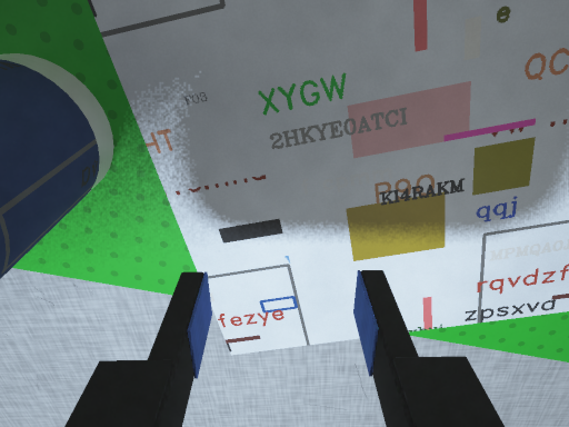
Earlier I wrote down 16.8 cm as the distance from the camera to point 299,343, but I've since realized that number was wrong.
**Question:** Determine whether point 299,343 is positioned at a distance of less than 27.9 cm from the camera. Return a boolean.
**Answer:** true

